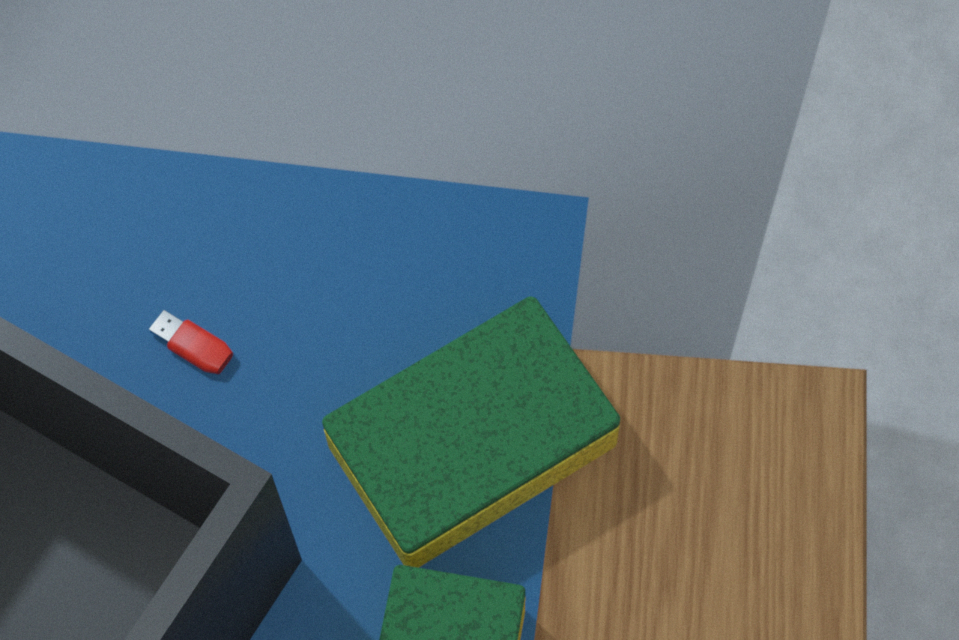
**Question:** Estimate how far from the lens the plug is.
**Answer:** Estimated at 89 cm.

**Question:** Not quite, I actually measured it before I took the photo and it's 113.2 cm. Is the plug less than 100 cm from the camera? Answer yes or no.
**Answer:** no

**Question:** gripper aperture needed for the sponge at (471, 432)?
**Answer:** 10 cm wide.

